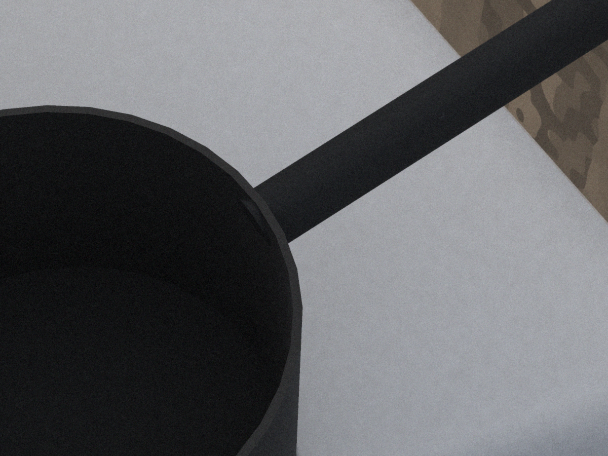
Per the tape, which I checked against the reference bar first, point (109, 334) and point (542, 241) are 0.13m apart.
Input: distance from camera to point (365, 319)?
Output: 0.519m.
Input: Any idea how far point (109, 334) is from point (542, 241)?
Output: 0.13m.
